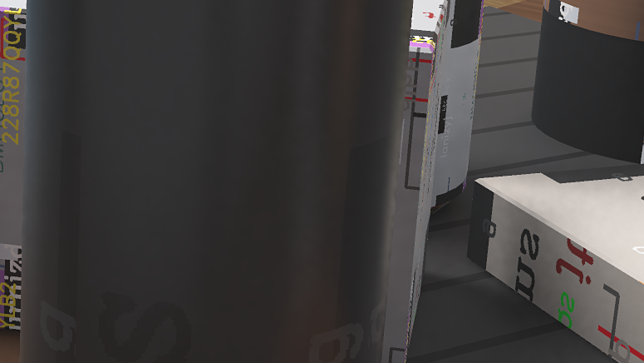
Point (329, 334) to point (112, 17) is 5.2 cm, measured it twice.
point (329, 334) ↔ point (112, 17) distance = 5.2 cm.
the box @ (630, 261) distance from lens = 39.2 cm.
